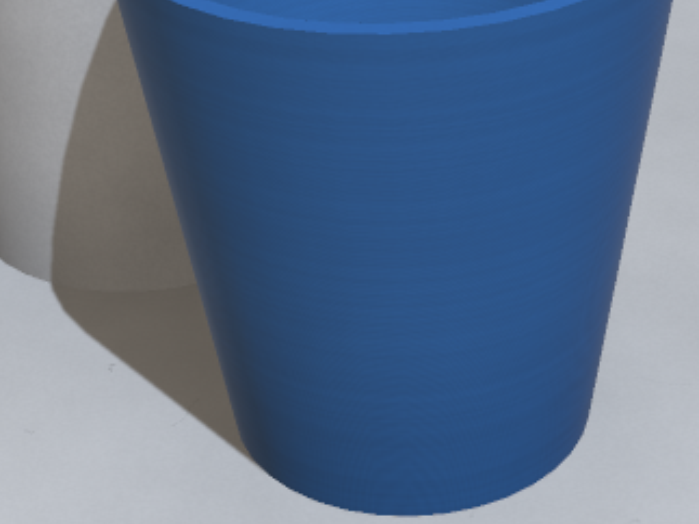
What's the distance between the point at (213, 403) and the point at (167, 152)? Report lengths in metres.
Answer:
around 0.063 meters
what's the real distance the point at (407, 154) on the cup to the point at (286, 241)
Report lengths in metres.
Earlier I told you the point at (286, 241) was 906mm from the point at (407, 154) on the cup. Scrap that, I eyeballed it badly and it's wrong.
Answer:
around 0.025 meters
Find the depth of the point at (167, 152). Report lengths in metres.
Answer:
around 0.297 meters
